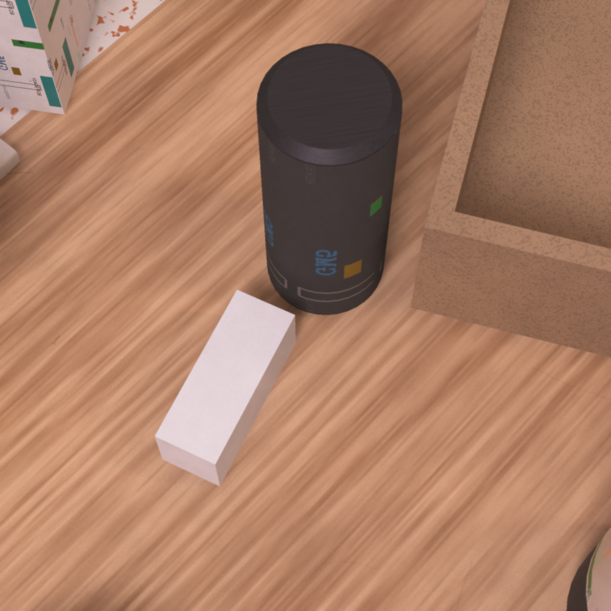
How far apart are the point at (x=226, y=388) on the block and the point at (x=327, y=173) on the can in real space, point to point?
about 11.2 cm
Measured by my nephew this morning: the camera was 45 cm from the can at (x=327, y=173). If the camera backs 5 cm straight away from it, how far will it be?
50 cm
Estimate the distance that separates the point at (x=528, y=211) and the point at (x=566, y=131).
about 4.9 cm
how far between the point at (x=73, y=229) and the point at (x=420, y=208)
about 16.3 cm
